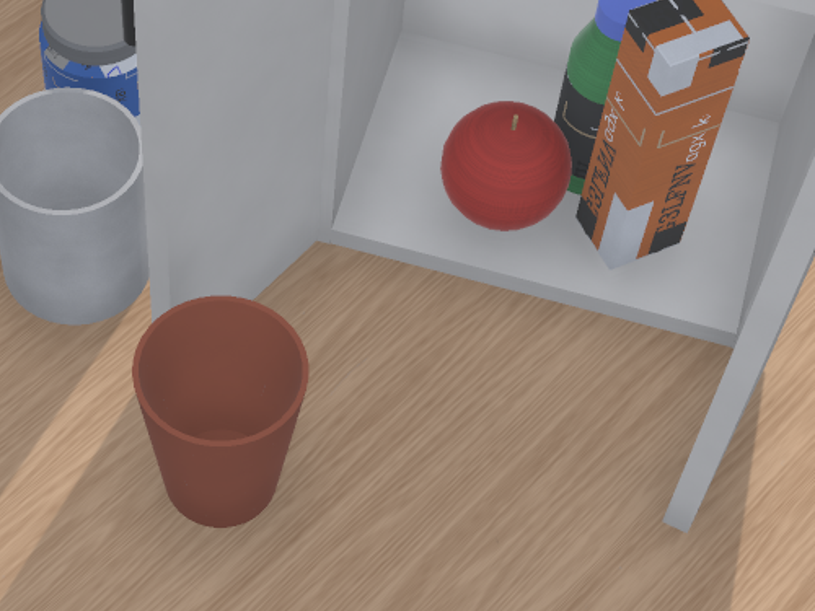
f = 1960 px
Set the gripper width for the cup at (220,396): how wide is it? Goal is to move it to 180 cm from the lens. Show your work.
Depth ≈ 92.1 cm
Edge pixels: (148, 433), (307, 383)
Apparent size = sqrt((307 - 148)^2 + (433 - 383)^2) = 167 px
Actual size = depth * apparent size / focal length = 92.1 * 167 / 1960 = 7.8 cm
